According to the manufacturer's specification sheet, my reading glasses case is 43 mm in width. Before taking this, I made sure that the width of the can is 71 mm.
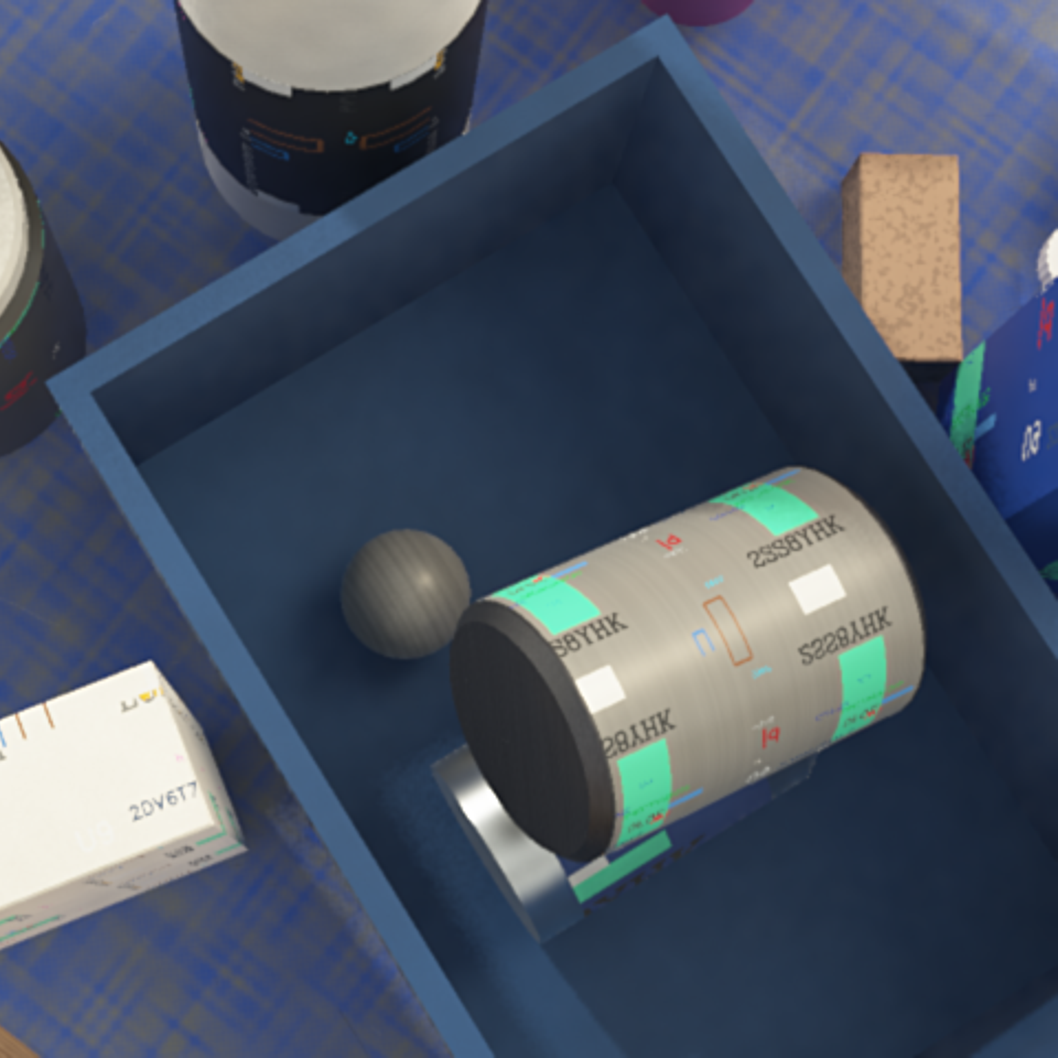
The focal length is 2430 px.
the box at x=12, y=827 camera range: 556 mm.
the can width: 71 mm.
